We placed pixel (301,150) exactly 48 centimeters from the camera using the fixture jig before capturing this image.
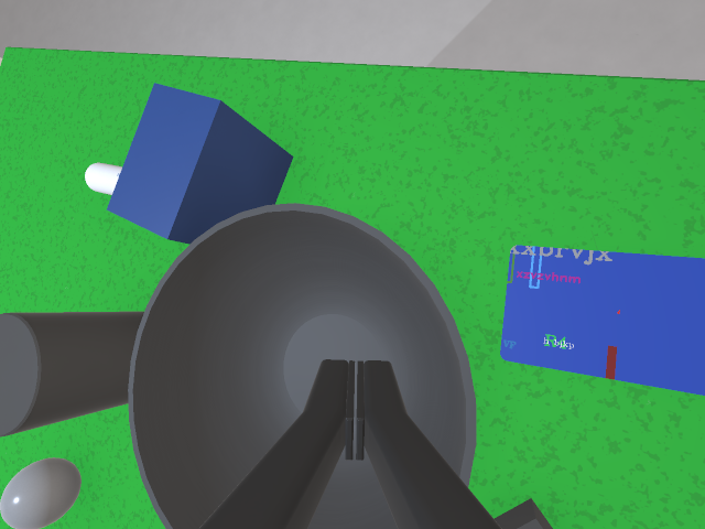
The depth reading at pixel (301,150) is 48 centimeters.
